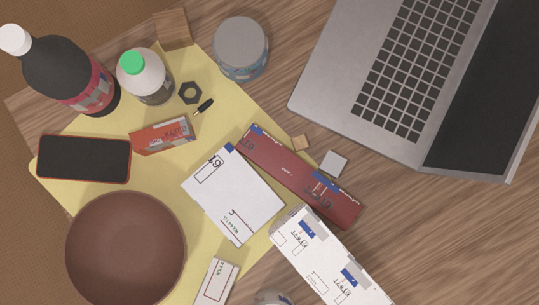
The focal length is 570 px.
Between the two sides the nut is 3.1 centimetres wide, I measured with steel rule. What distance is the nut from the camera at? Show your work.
True span = 3.1 cm (from the question)
Opposite edges: (182, 99), (197, 86)
Span in the image = √((197 − 182)² + (99 − 86)²) = 20 px
Distance = focal length × true span ÷ span in the image = 570 × 3.1 ÷ 20 = 88.3 cm
